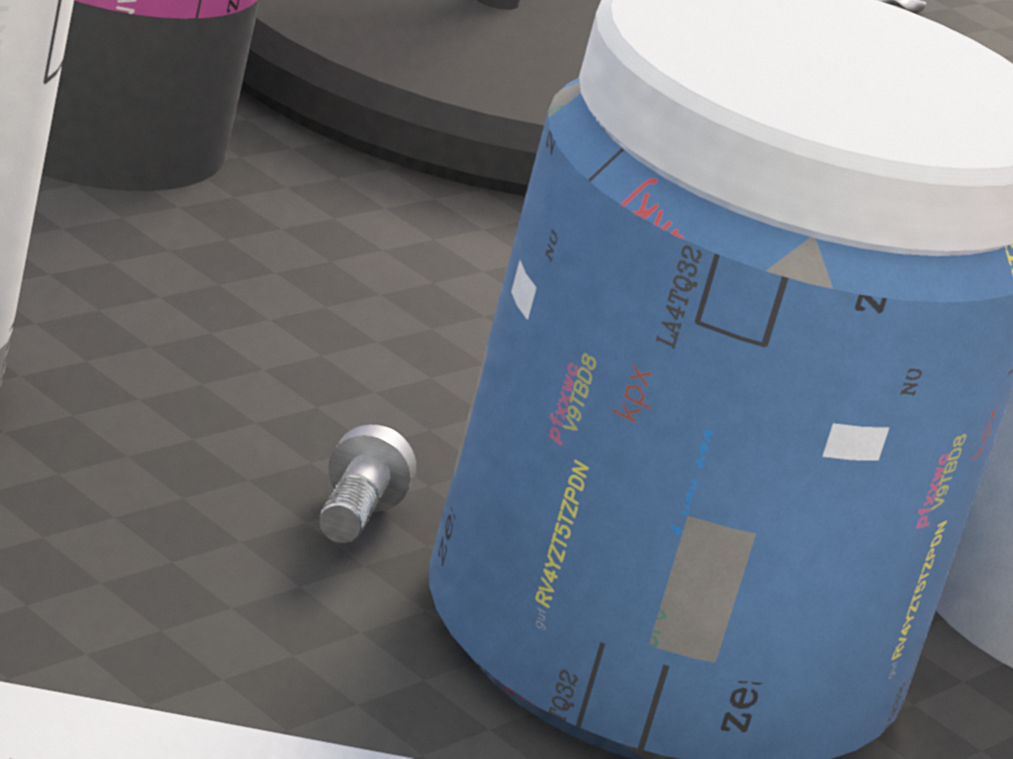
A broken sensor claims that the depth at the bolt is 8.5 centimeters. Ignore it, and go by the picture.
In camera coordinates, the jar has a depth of 46.2 centimeters.
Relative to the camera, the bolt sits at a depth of 53.7 centimeters.
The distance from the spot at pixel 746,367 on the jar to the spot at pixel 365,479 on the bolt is 10.1 centimeters.
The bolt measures 1.4 centimeters across.
